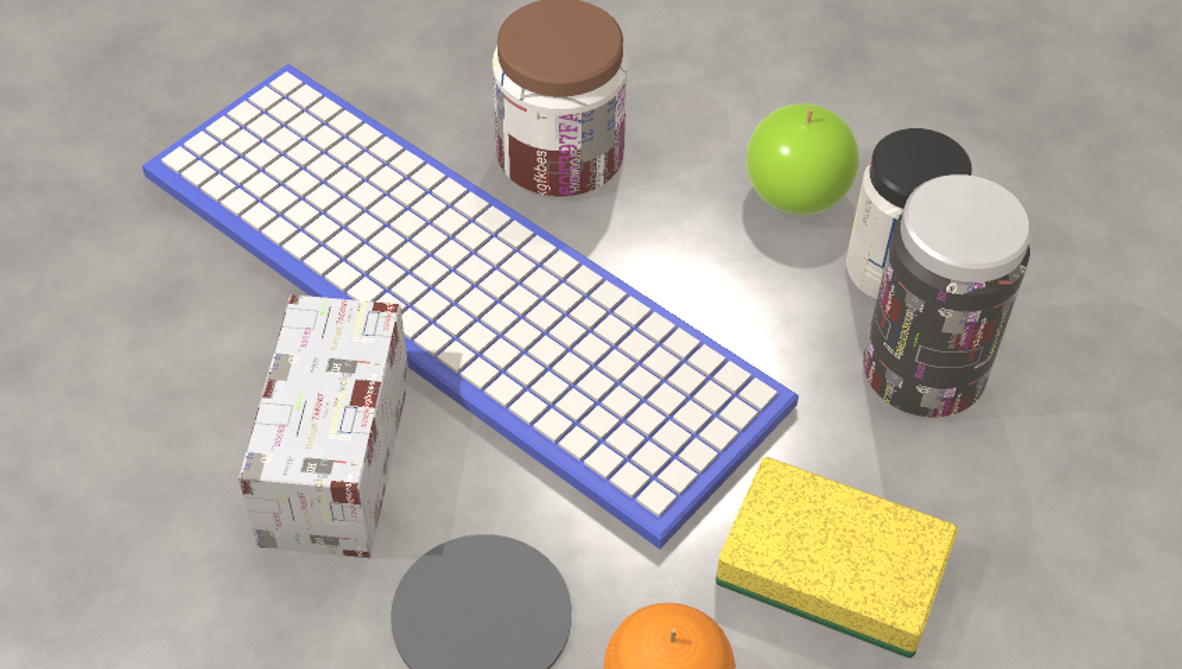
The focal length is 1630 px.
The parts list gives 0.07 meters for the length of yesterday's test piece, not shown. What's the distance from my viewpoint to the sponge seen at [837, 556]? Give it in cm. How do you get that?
True size ≈ 11.2 cm
Endpoints: (735, 520), (935, 592)
Apparent size = sqrt((935 - 735)^2 + (592 - 520)^2) = 213 px
Distance = focal length * true size / apparent size = 1630 * 11.2 / 213 = 85.7 cm
